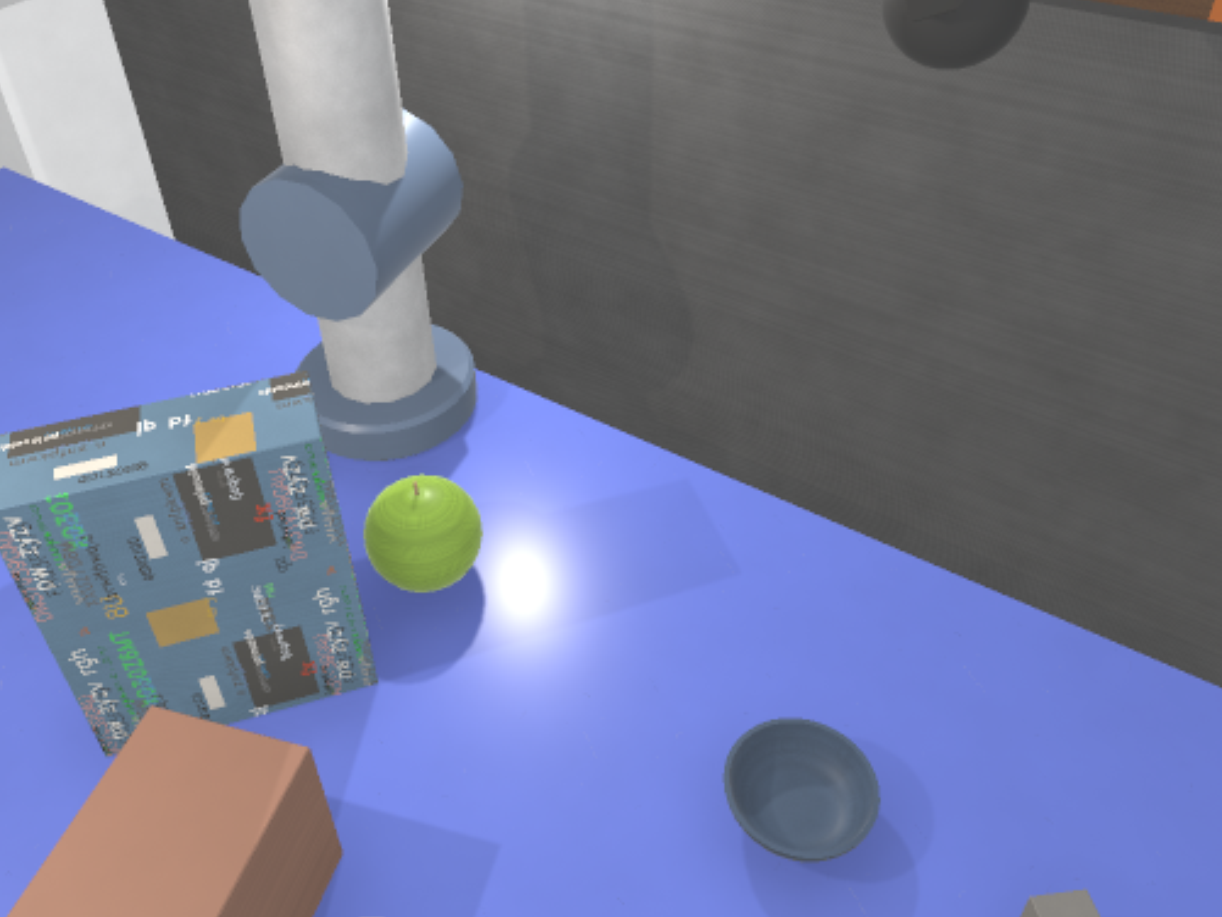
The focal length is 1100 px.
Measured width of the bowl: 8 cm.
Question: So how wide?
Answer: 8 cm

